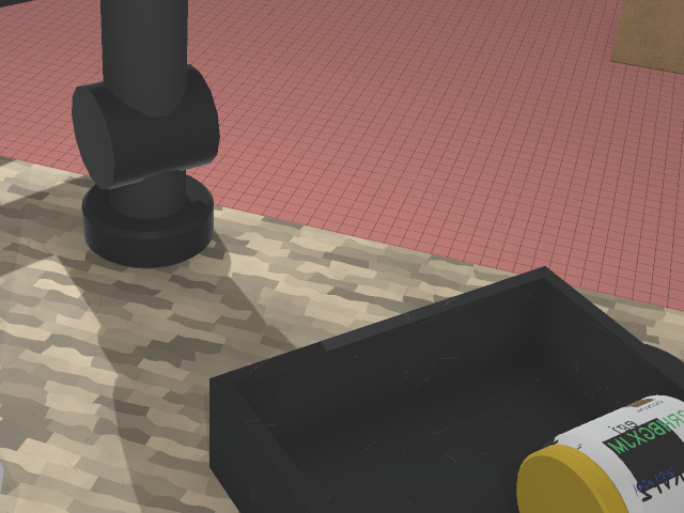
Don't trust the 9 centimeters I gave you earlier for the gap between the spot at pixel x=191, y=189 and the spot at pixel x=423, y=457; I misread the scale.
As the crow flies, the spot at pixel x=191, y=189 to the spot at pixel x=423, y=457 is 32 centimeters.
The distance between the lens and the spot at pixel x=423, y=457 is 68 centimeters.
